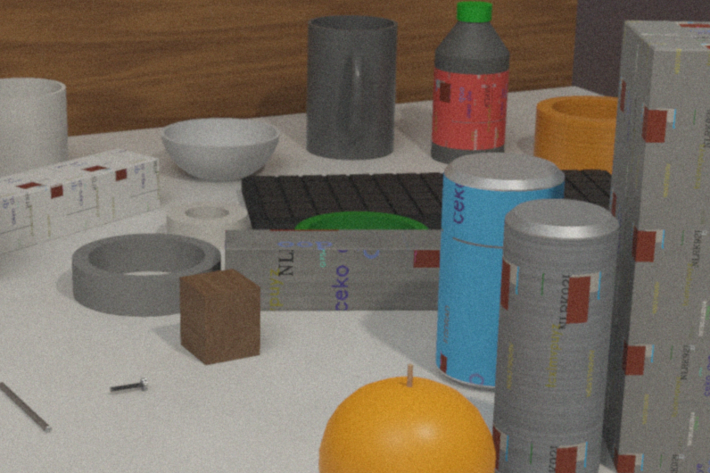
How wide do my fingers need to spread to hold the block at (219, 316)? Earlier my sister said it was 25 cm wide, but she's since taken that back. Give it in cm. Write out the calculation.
Depth ≈ 88.0 cm
Opposite edges: (181, 317), (260, 316)
Apparent span = √((260 - 181)² + (317 - 316)²) = 79 px
Focal length ≈ 1510 px
Actual span = depth · apparent span / focal length = 88.0 · 79 / 1510 = 4.6 cm
